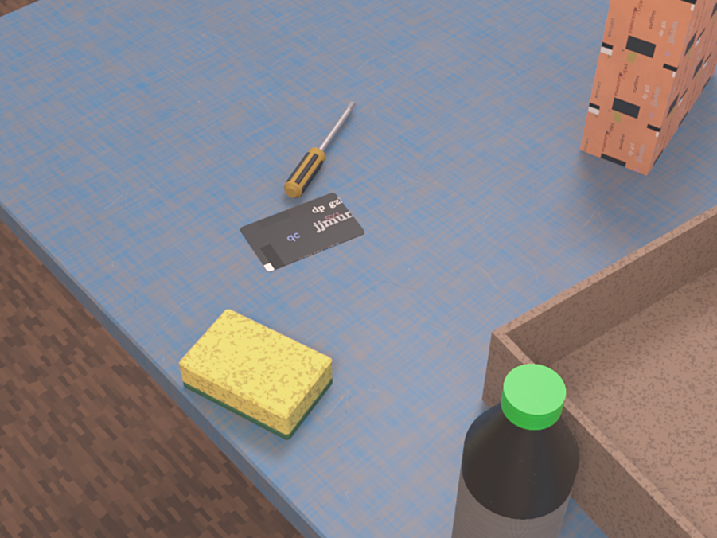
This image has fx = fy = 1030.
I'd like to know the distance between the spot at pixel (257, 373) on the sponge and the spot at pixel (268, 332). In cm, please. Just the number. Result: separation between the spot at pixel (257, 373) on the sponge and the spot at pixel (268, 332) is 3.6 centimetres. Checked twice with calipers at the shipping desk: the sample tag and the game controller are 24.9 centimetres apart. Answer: 3.6
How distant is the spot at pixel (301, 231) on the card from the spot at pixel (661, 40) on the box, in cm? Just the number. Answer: 31.2
